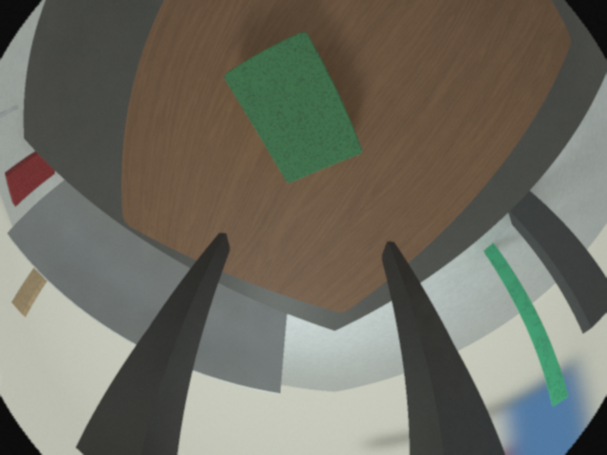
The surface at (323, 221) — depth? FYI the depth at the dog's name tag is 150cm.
roughly 24.7cm

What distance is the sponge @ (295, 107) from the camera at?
roughly 13.9cm

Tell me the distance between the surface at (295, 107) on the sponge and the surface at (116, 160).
roughly 24.5cm

